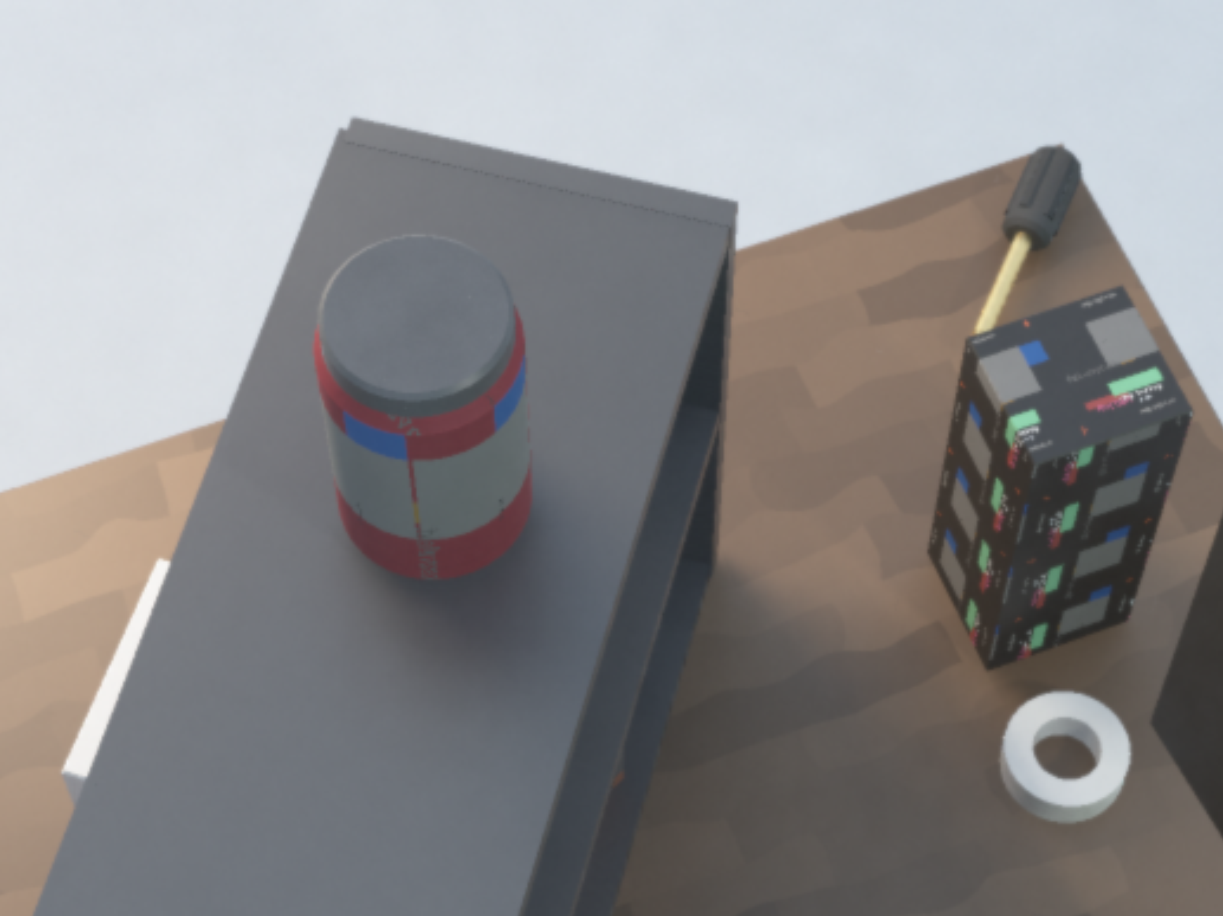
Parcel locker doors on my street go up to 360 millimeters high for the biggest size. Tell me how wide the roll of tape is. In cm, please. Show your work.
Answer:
Depth ≈ 142.1 cm
Opposite edges: (1006, 737), (1123, 776)
Span in the image = √((1123 − 1006)² + (776 − 737)²) = 123 px
Focal length ≈ 3070 px
Physical span = depth × span in the image / focal length = 142.1 × 123 / 3070 = 5.7 cm
